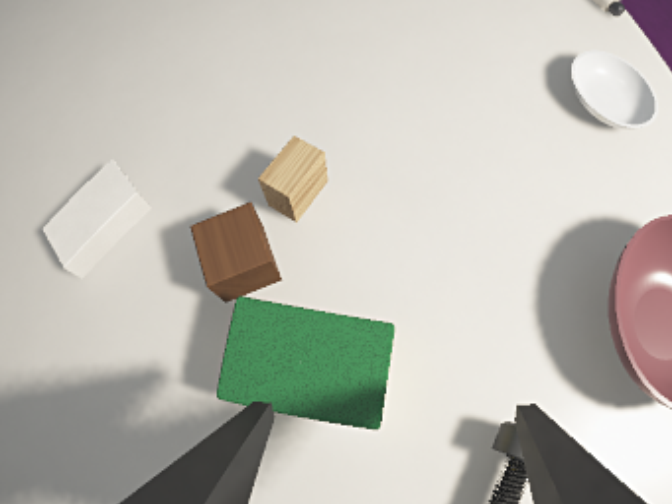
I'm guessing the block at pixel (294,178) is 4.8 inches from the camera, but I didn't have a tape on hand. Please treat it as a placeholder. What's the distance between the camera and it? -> 10.4 inches.
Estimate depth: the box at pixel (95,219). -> 10.9 inches.
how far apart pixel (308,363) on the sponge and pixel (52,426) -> 8 inches.
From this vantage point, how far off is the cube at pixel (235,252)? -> 9.8 inches.
